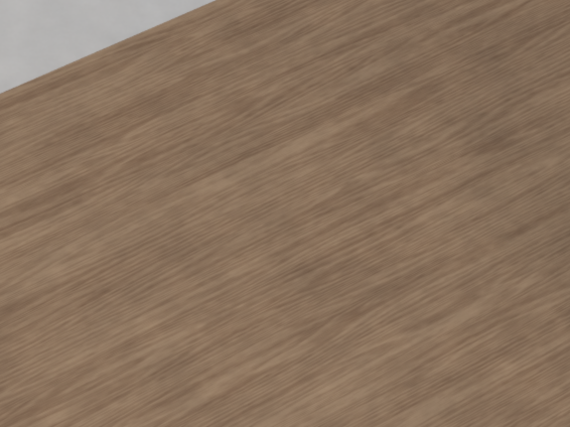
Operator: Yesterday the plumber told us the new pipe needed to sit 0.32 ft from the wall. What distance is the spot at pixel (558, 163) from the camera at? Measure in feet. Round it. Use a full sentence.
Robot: Along the camera's viewing axis, the spot at pixel (558, 163) is 8 ft out.
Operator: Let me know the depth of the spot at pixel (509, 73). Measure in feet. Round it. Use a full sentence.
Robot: Seen from the camera, the spot at pixel (509, 73) lies at a depth of 9 ft.
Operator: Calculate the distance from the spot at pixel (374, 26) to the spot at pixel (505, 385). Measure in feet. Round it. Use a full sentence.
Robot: The 3D distance between the spot at pixel (374, 26) and the spot at pixel (505, 385) comes to 2 ft.
